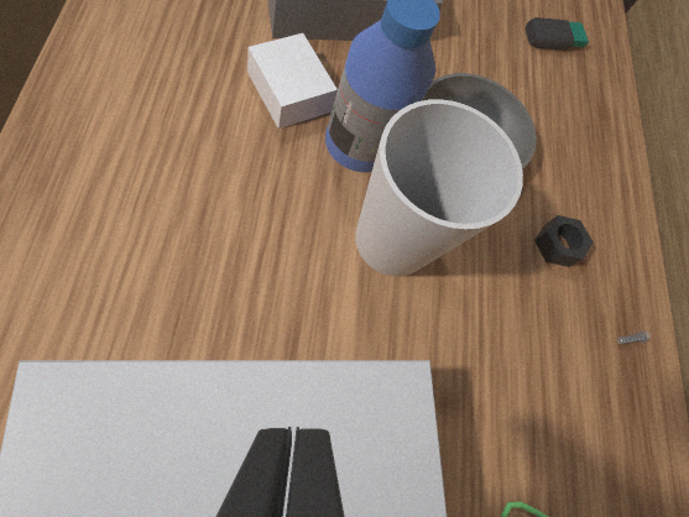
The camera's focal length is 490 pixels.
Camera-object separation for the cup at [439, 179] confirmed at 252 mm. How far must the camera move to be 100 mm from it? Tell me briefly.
That comes to 152 mm.
